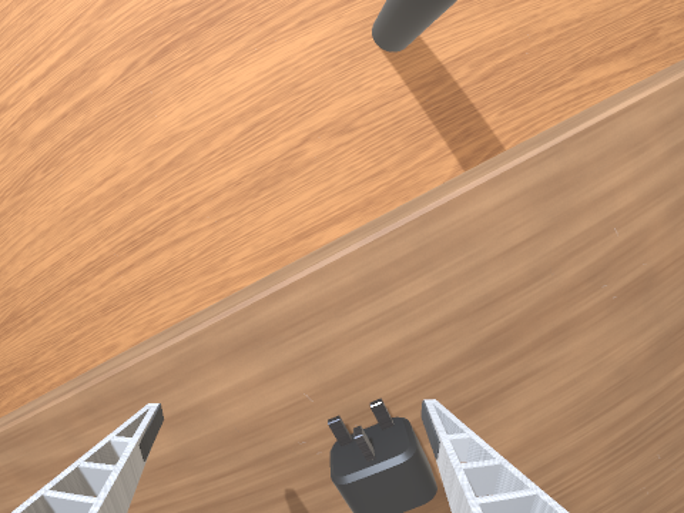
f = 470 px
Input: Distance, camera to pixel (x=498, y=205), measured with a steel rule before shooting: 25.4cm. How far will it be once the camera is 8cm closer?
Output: 17.4cm
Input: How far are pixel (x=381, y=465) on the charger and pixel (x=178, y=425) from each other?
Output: approx. 13.2cm
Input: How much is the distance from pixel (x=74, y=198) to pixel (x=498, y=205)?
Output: approx. 132.9cm
